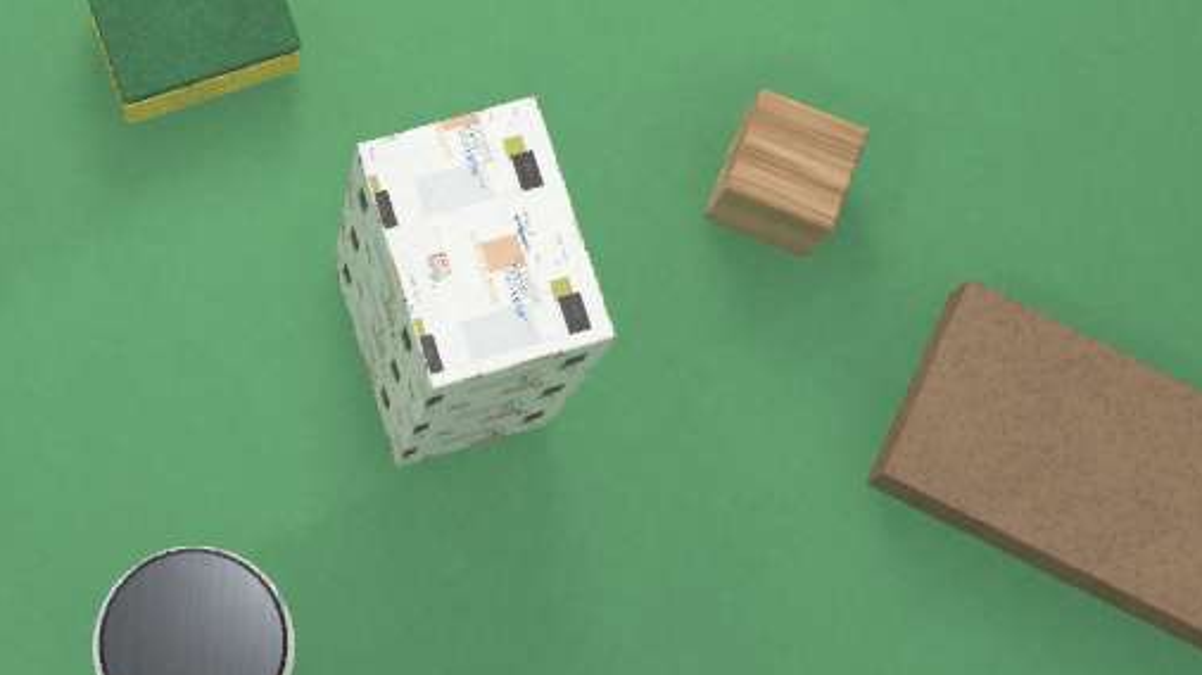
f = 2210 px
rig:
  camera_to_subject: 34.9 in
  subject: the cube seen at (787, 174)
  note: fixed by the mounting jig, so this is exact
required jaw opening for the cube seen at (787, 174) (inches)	1.9
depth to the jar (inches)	29.3
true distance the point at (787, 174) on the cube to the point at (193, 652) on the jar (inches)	12.6
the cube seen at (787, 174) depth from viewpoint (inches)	34.9
